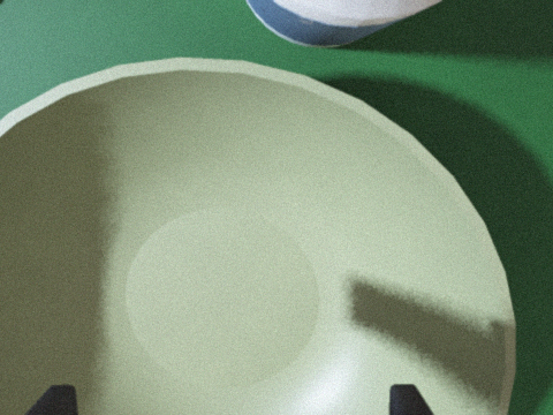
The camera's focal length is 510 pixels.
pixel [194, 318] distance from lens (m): 0.2
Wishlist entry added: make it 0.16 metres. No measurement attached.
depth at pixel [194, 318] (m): 0.2
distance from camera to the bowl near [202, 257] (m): 0.2
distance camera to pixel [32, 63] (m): 0.18
